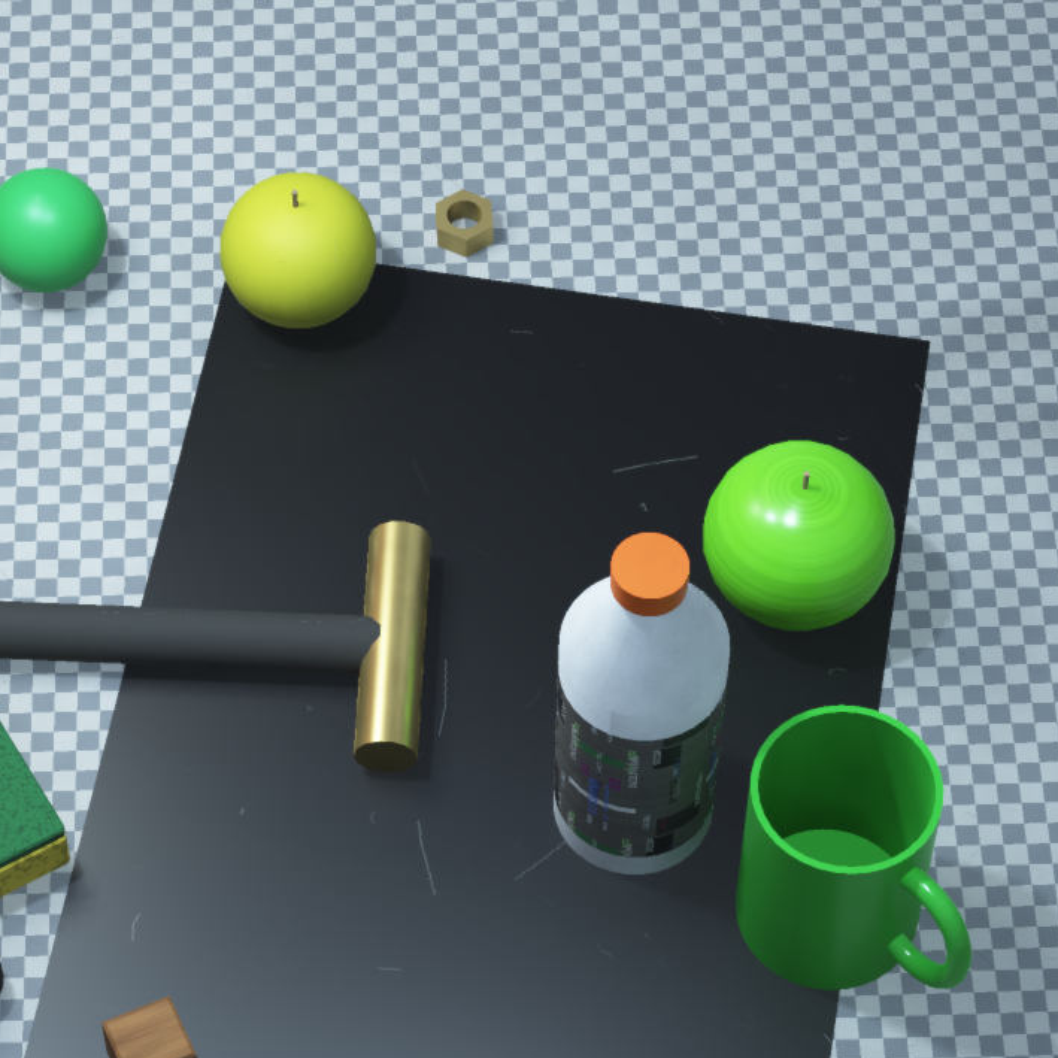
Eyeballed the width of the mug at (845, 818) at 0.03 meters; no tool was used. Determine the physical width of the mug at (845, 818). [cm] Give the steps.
Distance ≈ 155.8 cm
Endpoints: (743, 849), (934, 846)
Size in the image = √((934 - 743)² + (849 - 846)²) = 191 px
Focal length ≈ 3960 px
True size = distance × size in the image / focal length = 155.8 × 191 / 3960 = 7.5 cm
